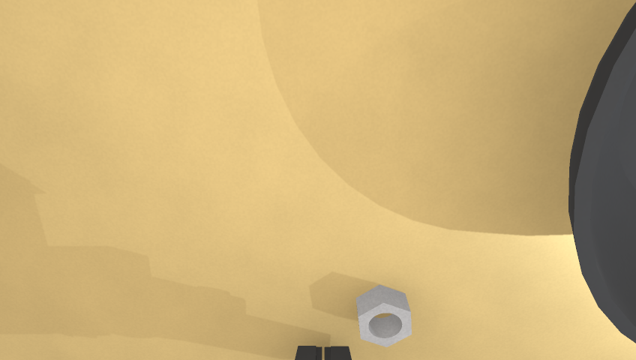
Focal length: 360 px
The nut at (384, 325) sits 4.7 in from the camera.
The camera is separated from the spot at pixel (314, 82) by 3.6 in.
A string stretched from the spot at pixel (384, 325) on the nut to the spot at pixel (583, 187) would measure 3 in.
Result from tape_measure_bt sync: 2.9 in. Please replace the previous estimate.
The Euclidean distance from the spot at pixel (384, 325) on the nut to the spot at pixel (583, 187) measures 2.9 in.
